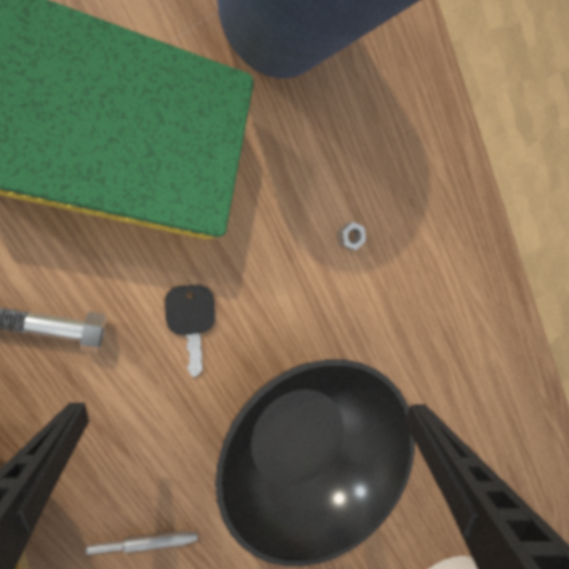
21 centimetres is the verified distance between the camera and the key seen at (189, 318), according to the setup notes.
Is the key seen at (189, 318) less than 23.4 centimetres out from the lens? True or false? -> True
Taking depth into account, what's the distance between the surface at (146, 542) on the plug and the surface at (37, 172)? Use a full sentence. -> As the crow flies, the surface at (146, 542) on the plug to the surface at (37, 172) is 21.1 centimetres.
